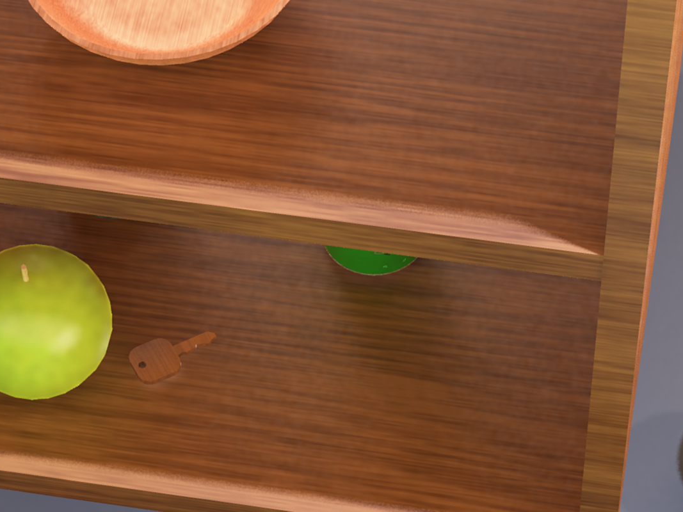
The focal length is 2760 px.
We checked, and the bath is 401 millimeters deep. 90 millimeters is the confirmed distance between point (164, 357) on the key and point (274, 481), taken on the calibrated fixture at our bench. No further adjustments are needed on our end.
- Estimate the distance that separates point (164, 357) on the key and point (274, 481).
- 90 millimeters.
